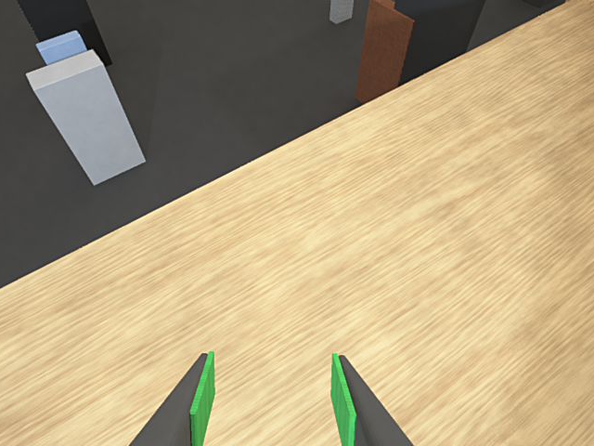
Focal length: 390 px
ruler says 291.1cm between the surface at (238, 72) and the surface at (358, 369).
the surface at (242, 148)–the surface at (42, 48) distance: 123.9cm
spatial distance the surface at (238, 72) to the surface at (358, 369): 291.1cm
